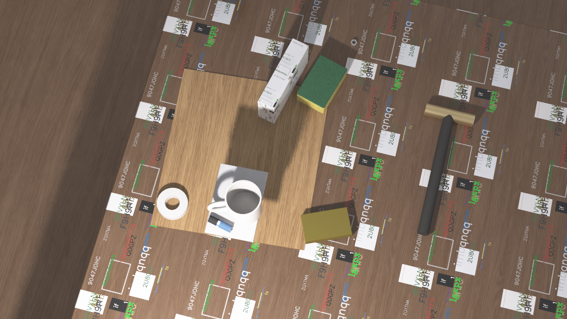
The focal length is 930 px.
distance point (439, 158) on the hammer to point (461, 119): 0.1 meters
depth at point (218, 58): 2.1 meters
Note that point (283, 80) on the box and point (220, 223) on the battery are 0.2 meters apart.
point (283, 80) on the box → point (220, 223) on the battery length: 0.2 meters
